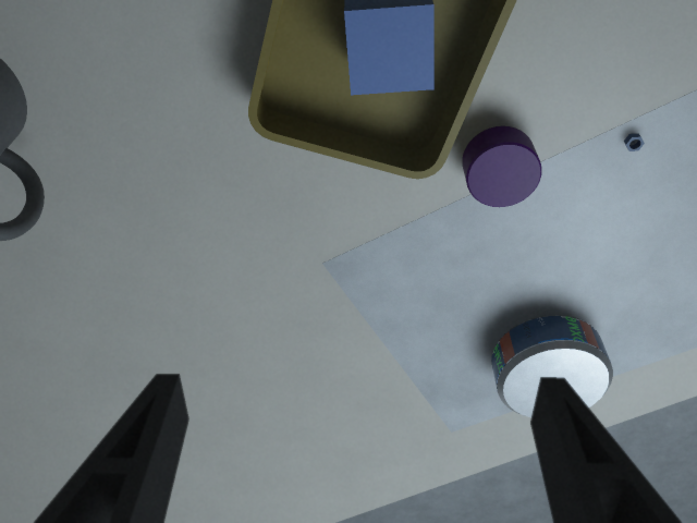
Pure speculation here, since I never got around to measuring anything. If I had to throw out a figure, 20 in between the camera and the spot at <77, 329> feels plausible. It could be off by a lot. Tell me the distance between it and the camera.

approx. 21 in

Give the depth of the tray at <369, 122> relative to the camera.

approx. 16 in

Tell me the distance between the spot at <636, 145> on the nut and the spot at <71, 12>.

approx. 13 in

